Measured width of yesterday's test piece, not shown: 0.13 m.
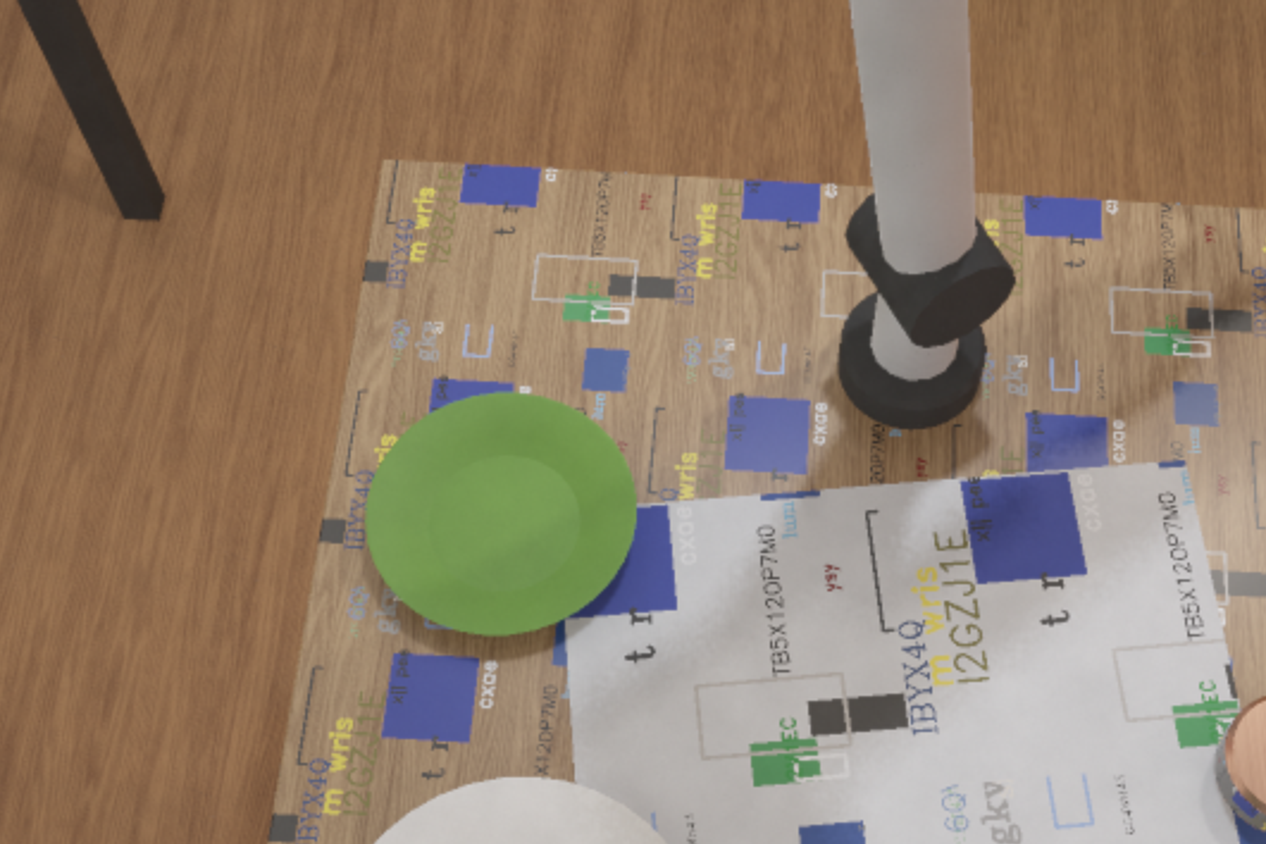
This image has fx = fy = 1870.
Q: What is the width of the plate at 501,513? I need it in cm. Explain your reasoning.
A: Depth ≈ 122.7 cm
Opposite edges: (365, 513), (635, 513)
Size in pixels = 635 − 365 = 270 px
True size = depth × size in pixels ÷ focal length = 122.7 × 270 ÷ 1870 = 17.7 cm
